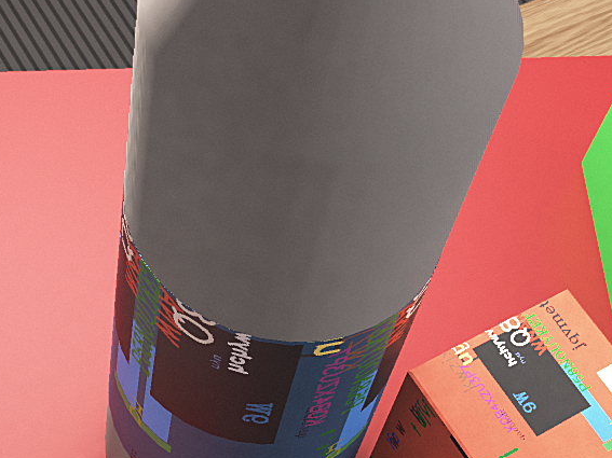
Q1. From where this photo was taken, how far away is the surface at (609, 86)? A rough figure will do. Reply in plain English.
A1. 64 centimetres, roughly.

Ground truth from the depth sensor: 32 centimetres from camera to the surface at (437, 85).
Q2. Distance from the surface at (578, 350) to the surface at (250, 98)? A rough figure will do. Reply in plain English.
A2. Straight line: 21 centimetres.

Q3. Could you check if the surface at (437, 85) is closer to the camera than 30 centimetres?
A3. no

